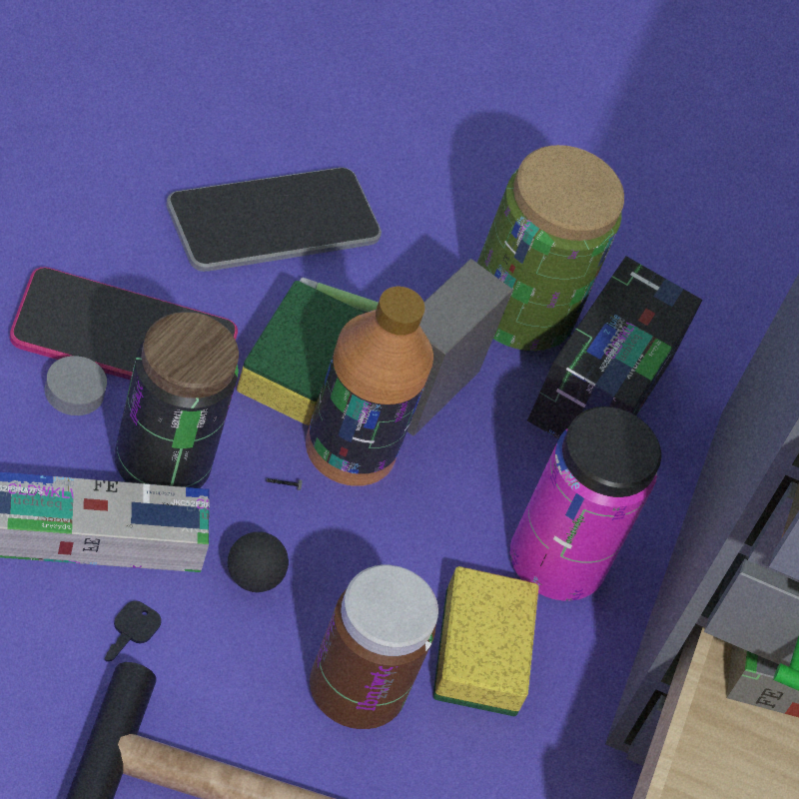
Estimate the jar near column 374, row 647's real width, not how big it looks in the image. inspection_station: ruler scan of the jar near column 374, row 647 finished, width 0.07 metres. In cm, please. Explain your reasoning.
Actual span ≈ 7.0 cm, as given
Answer: 7.0 cm
